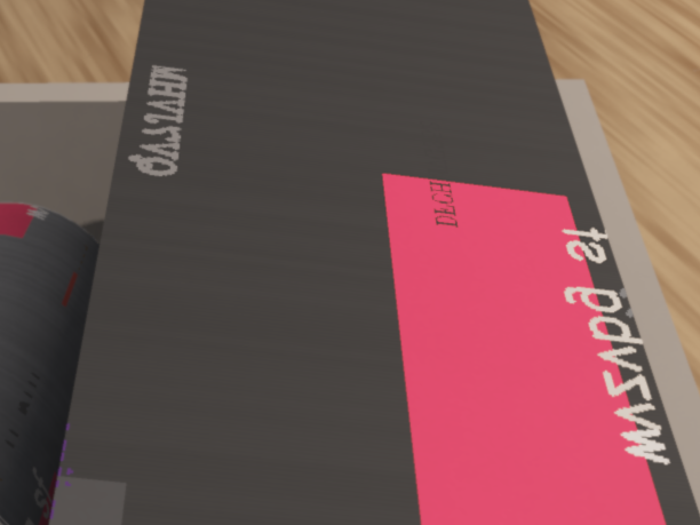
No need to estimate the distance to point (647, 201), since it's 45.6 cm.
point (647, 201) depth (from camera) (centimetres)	45.6
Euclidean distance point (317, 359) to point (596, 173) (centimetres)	20.9
